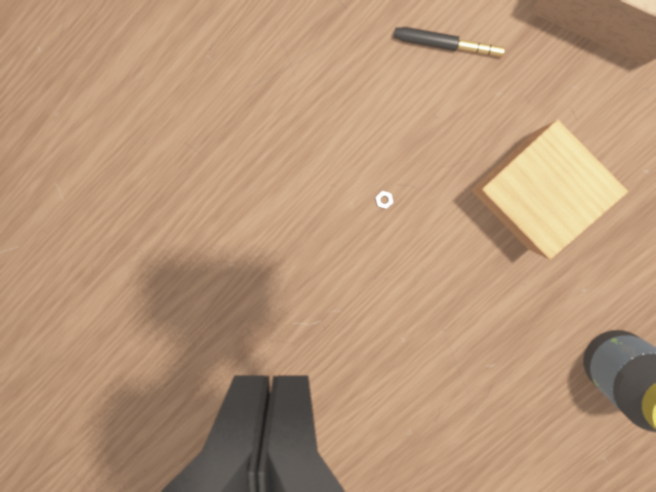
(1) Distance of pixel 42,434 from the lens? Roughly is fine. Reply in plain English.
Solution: Measured from the camera, pixel 42,434 is 0.43 metres away.
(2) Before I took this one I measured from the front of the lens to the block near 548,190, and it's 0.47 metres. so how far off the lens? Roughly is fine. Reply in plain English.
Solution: The depth of the block near 548,190 is 0.47 metres.
